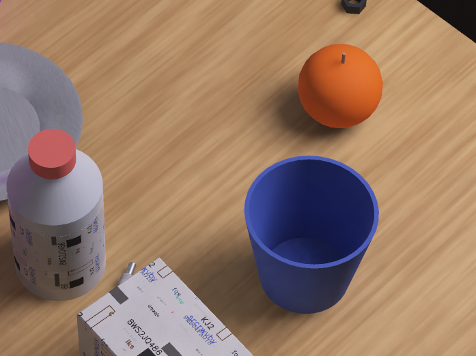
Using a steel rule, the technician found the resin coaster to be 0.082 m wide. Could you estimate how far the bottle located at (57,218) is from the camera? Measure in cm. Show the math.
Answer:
Real span: about 6.1 cm
Edge pixels: (9, 219), (103, 210)
Span in the image = sqrt((103 - 9)^2 + (219 - 210)^2) = 94 px
Focal length: about 2040 px
Depth = focal length * real span / span in the image = 2040 * 6.1 / 94 = 132.4 cm
